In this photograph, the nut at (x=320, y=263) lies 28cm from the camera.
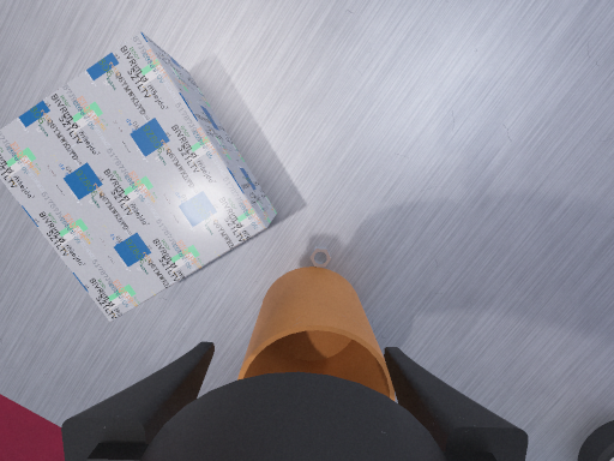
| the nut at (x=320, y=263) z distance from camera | 28cm |
